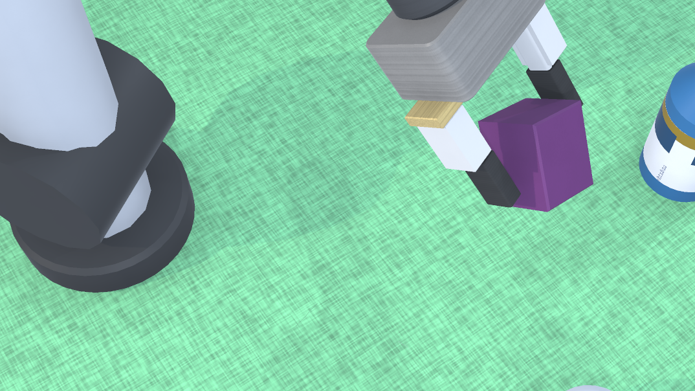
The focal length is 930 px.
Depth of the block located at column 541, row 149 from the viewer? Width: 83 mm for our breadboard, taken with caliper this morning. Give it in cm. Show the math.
Real size ≈ 4.3 cm
Opposite edges: (505, 168), (585, 133)
Apparent size = √((585 − 505)² + (168 − 133)²) = 87 px
Distance = focal length × real size ÷ apparent size = 930 × 4.3 ÷ 87 = 46.0 cm
